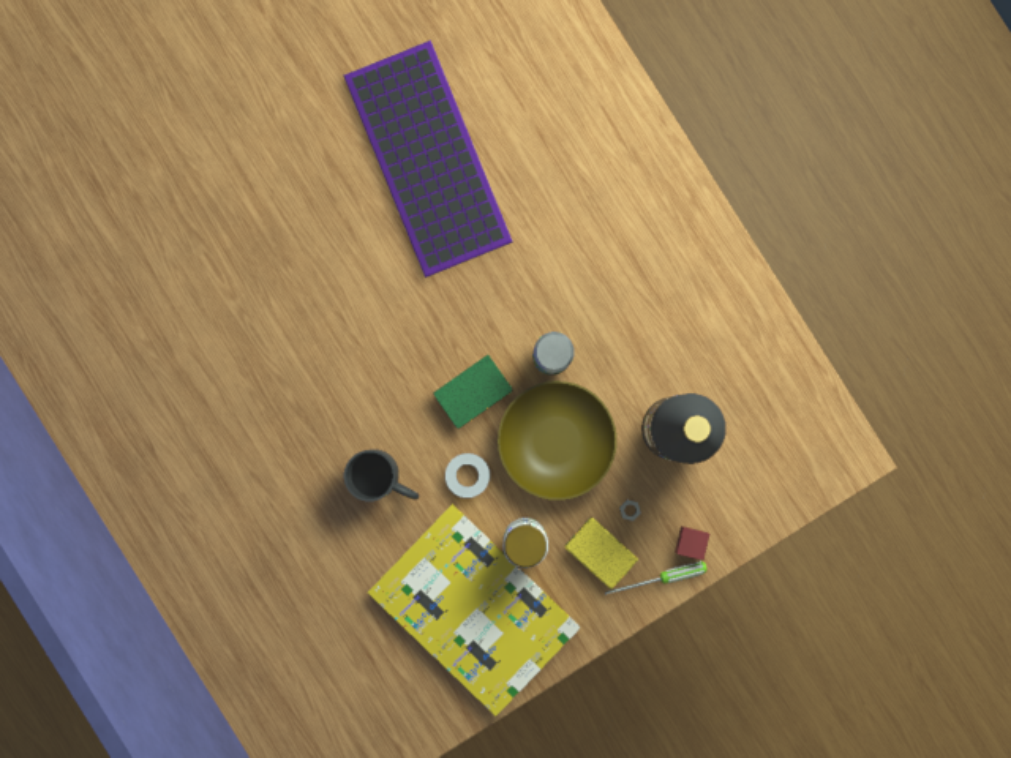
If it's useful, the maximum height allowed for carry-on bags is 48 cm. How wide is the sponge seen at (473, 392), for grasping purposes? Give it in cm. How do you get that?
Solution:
Depth ≈ 235.6 cm
Edge pixels: (460, 373), (485, 409)
Size in the image = √((485 - 460)² + (409 - 373)²) = 44 px
Focal length ≈ 1730 px
True size = depth × size in the image / focal length = 235.6 × 44 / 1730 = 6.0 cm
